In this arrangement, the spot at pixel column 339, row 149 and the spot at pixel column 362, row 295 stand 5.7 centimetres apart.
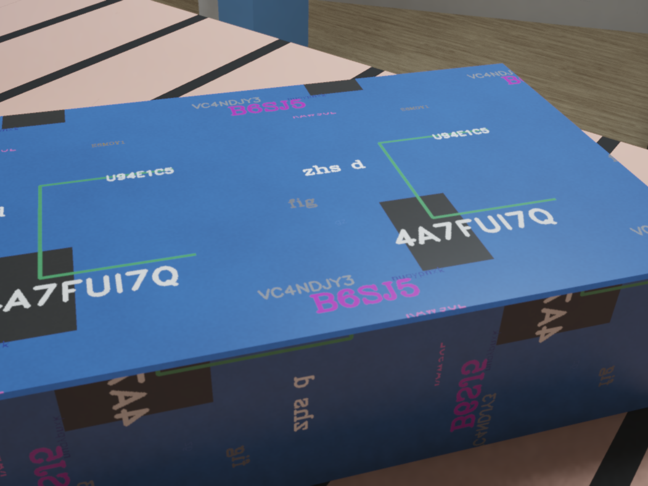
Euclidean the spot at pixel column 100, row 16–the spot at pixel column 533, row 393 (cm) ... 30.8
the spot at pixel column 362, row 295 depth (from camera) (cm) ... 14.9
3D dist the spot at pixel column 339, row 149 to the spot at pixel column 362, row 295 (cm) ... 5.7
